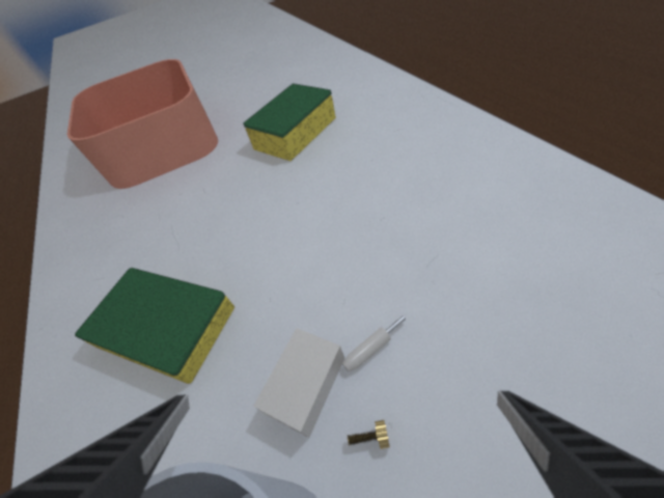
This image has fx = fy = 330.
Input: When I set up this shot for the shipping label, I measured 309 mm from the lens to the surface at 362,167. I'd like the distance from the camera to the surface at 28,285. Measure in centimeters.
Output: 143.9 cm
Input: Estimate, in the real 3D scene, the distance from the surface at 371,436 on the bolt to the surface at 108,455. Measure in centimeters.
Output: 12.9 cm
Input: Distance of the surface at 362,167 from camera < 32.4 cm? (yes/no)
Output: Yes
